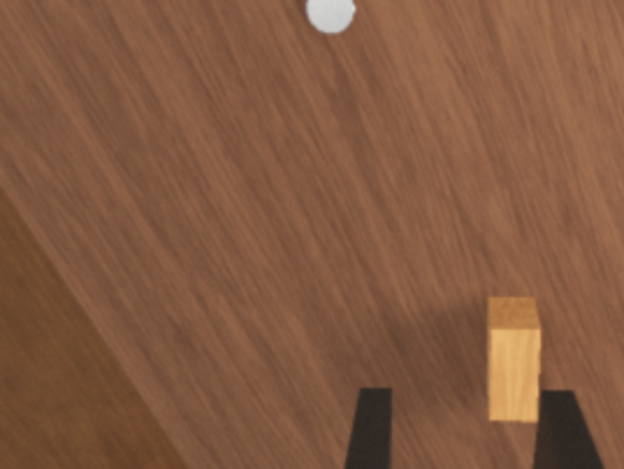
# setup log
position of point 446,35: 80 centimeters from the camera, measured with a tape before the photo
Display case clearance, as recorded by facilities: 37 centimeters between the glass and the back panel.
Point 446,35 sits 80 centimeters from the camera.
